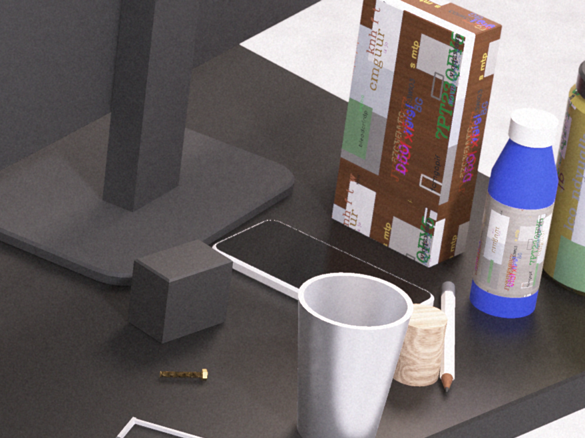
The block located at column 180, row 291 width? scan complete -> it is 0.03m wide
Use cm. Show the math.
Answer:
Real size = 3.0 cm (your figure)
So the width is 3.0 cm.
